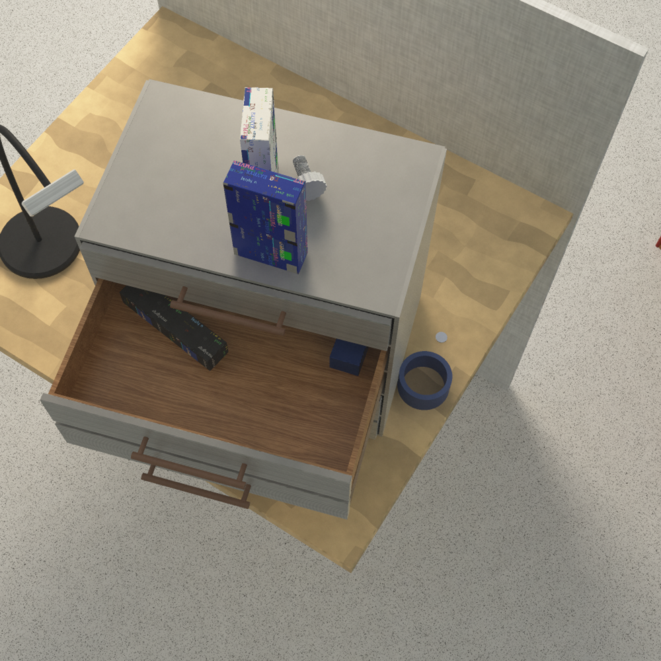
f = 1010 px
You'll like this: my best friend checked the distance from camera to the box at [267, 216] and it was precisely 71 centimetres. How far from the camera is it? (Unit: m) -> 0.71 metres
